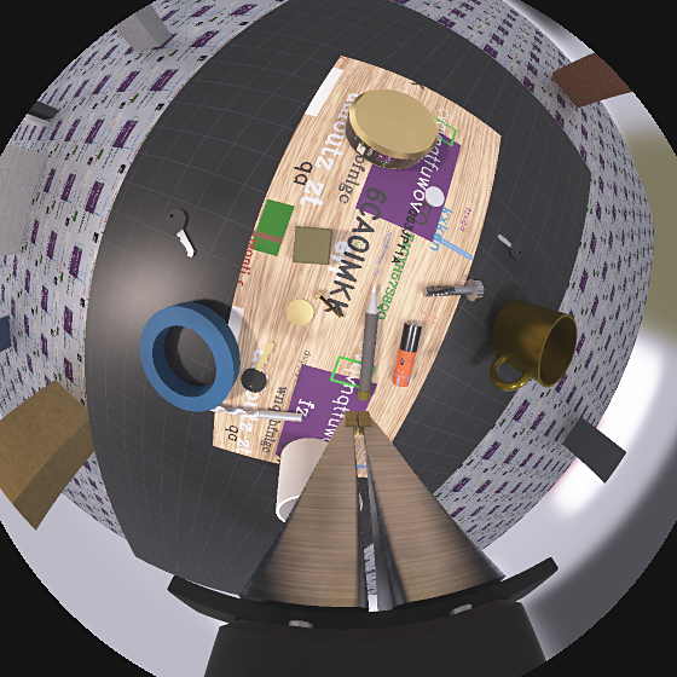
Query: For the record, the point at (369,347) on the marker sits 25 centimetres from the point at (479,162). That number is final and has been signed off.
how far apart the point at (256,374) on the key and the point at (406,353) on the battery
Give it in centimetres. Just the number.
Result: 15
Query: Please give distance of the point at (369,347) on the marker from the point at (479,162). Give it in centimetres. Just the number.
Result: 25
